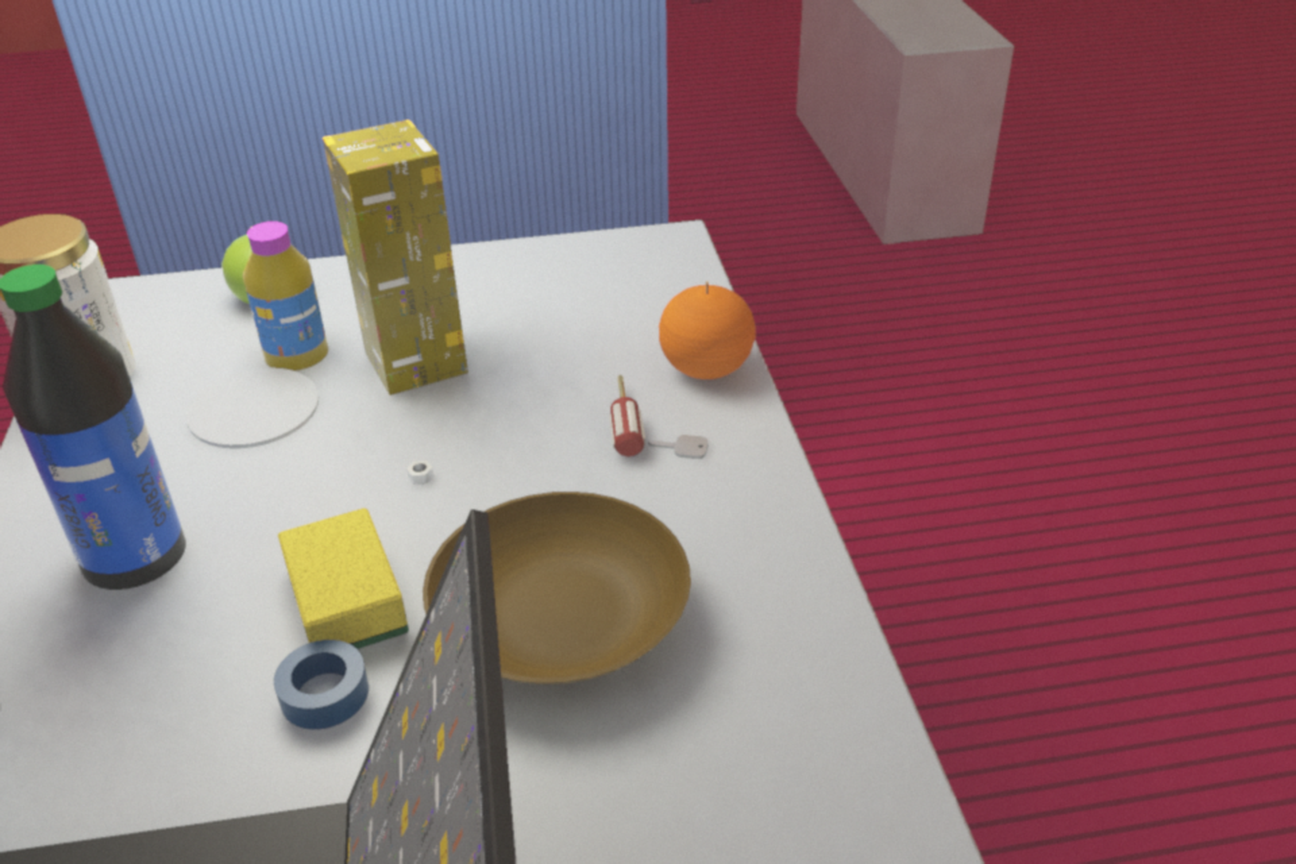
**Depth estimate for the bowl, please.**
approx. 0.773 m

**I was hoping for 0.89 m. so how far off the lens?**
approx. 0.773 m

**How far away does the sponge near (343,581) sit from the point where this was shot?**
approx. 0.739 m

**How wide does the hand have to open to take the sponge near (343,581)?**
approx. 0.058 m

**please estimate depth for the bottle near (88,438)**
approx. 0.713 m

